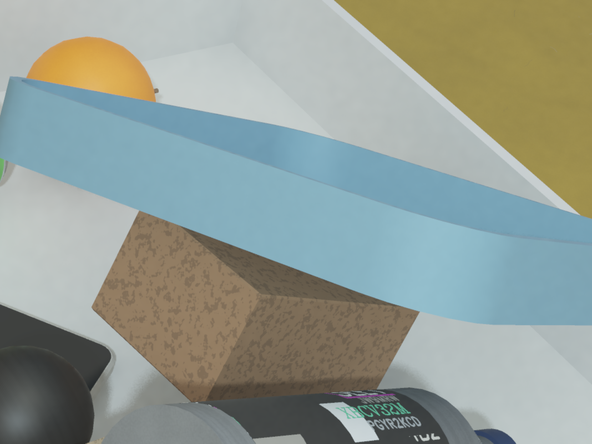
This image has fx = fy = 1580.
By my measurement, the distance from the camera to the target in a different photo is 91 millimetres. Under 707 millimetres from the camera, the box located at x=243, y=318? yes
